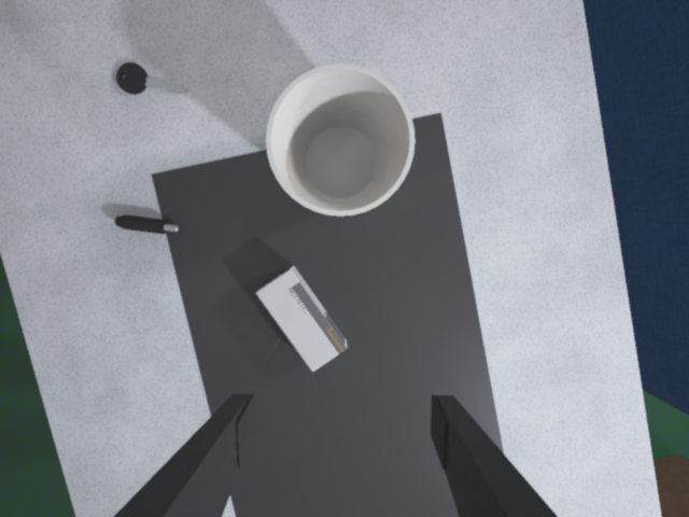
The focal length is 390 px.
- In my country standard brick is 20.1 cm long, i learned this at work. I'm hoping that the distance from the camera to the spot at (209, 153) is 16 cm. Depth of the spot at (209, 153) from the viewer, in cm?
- That's 32 cm.
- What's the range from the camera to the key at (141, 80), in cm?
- Estimated at 31.2 cm.
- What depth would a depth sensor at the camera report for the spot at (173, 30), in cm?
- 31.2 cm.
